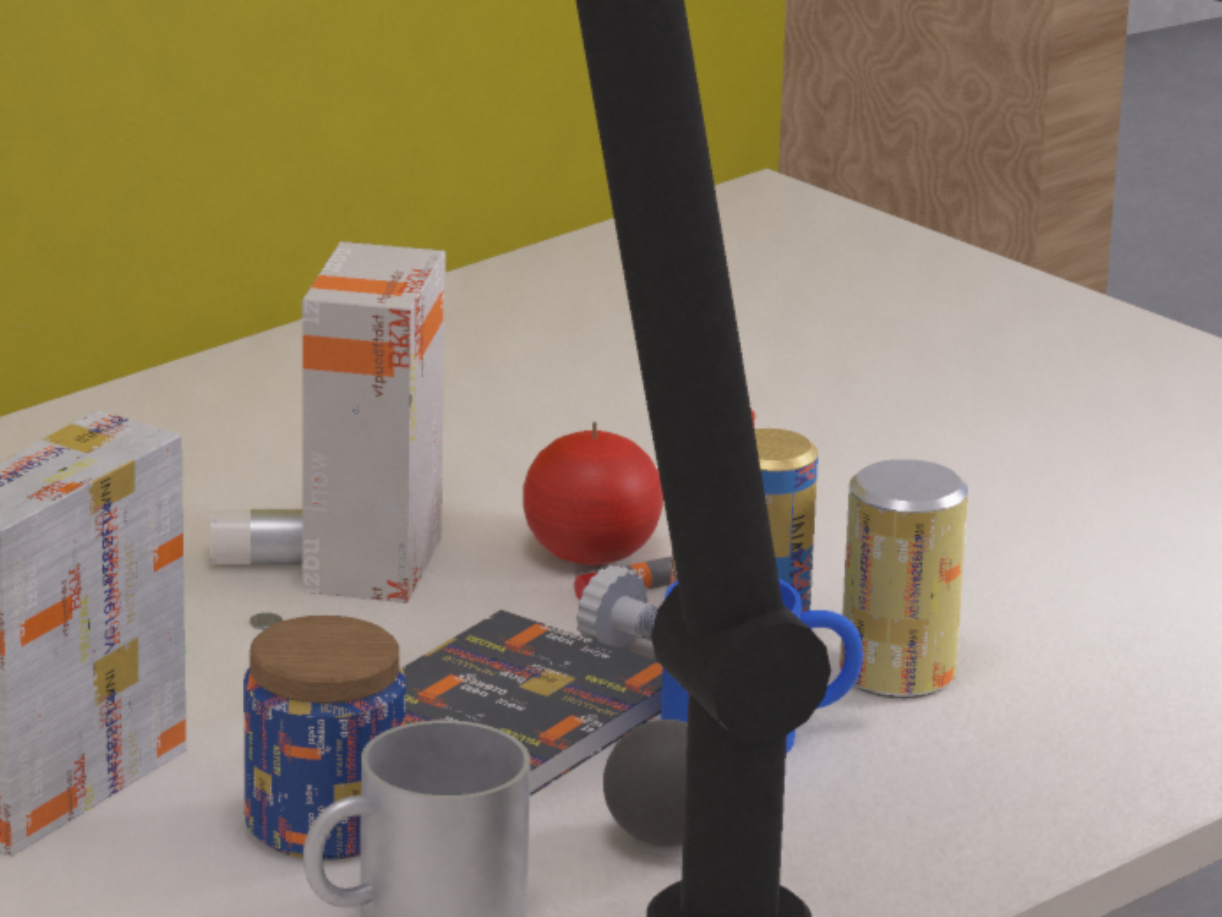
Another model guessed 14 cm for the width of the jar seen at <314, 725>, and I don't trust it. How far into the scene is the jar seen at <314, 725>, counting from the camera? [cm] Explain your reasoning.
Actual size: about 7.0 cm
Endpoints: (244, 737), (372, 737)
Size in pixels = 372 - 244 = 128 px
Focal length: about 4790 px
Depth = focal length * actual size / size in pixels = 4790 * 7.0 / 128 = 262.0 cm
